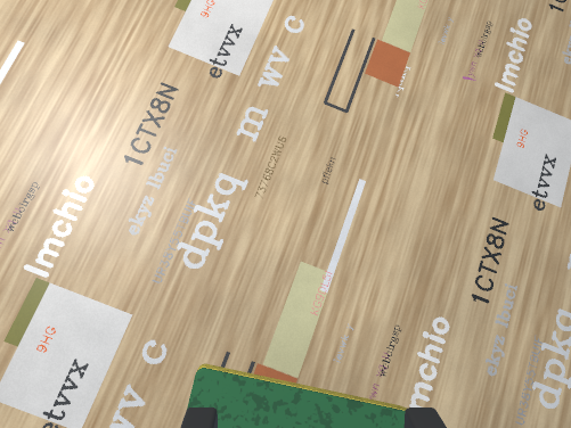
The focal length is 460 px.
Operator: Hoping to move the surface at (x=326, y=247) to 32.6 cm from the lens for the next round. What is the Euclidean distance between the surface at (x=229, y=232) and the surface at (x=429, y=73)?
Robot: roughly 15.1 cm
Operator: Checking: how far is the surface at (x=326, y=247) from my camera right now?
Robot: roughly 24.2 cm
